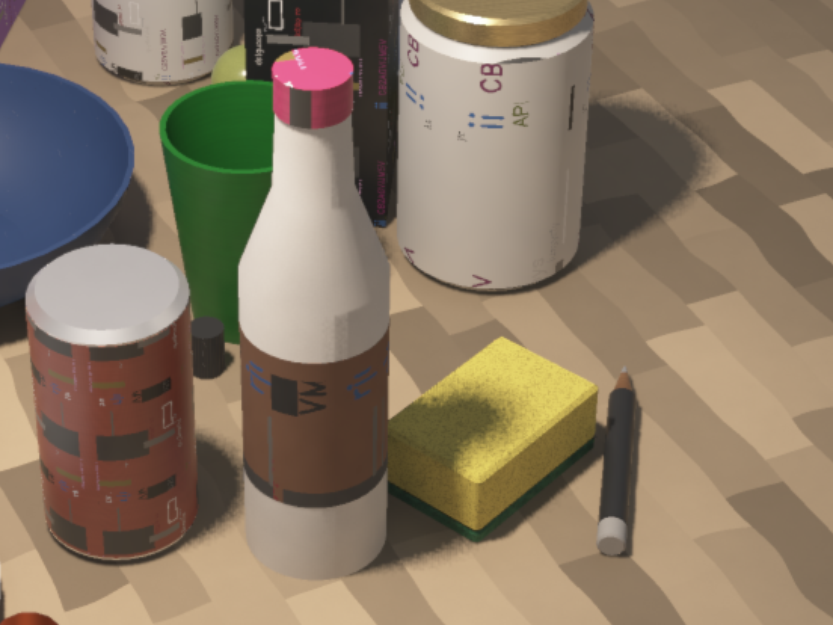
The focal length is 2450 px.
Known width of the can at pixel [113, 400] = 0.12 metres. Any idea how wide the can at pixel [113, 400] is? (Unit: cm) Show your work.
Real span = 12.0 cm (your figure)
No estimate is needed, so the answer is 12.0 cm.
